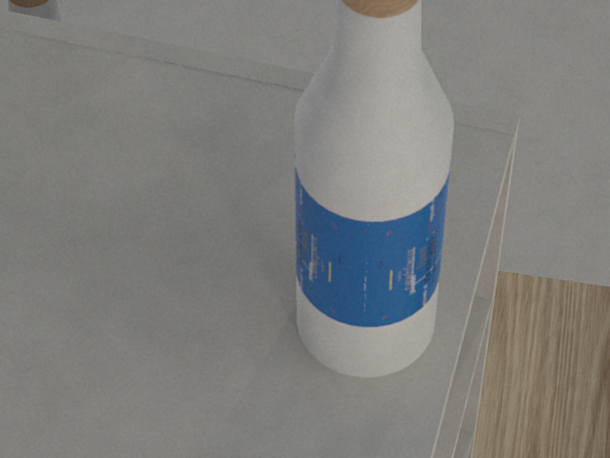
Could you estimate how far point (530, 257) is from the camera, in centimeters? 249
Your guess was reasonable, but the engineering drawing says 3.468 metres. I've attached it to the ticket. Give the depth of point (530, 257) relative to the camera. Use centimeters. 346.8
